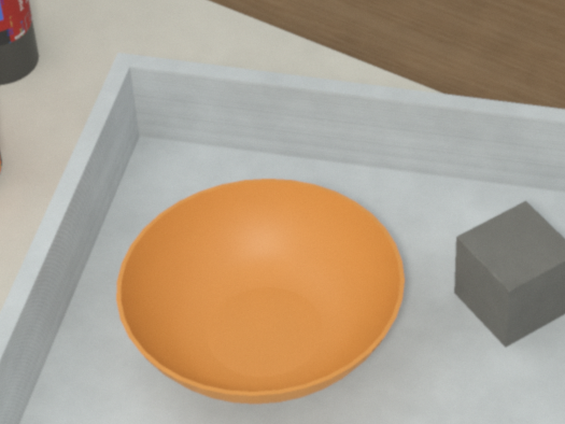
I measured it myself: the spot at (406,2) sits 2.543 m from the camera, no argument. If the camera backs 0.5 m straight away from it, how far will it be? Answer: 3.043 m.
